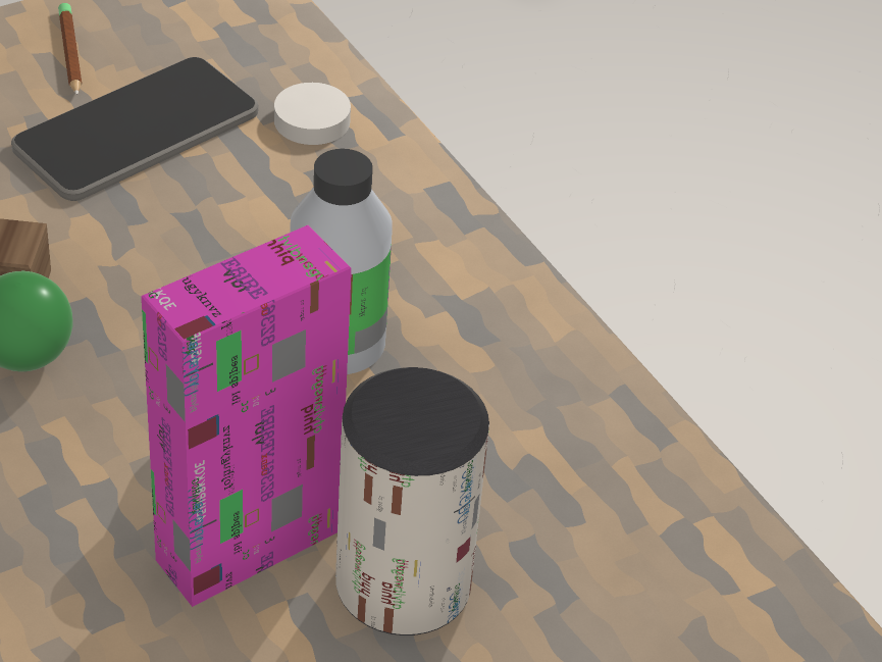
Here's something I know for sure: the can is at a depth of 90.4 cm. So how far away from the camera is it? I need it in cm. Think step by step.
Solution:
Depth = 90.4 cm (given)
No estimate is needed, so the answer is 90.4 cm.
